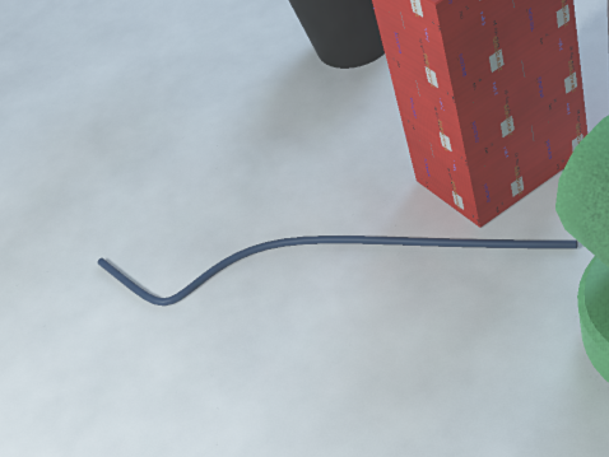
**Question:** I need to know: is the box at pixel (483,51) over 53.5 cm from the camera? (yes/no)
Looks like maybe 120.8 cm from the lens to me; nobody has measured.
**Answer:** Yes

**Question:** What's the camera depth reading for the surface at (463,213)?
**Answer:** About 78.8 cm

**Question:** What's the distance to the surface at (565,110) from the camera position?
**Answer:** About 76.7 cm

